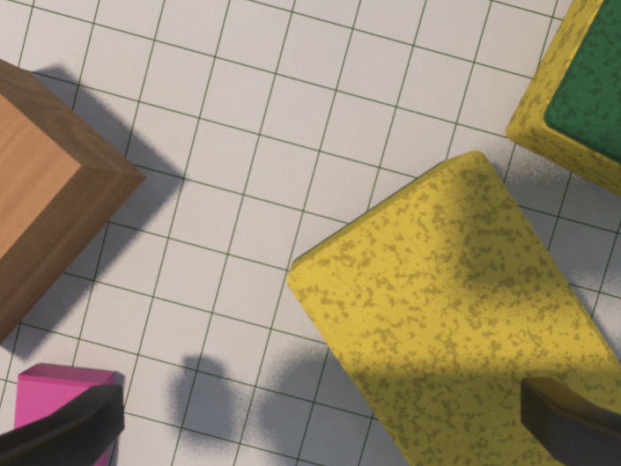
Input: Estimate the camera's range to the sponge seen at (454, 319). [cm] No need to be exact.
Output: About 14 centimetres.
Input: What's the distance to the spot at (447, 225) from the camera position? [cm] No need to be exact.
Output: About 14 centimetres.
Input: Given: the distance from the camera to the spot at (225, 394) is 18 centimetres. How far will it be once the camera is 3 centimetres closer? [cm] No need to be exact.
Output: 15 centimetres.
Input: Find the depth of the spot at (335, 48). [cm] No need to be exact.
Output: About 17 centimetres.
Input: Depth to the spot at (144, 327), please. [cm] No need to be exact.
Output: About 18 centimetres.
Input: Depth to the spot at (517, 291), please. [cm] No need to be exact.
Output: About 14 centimetres.
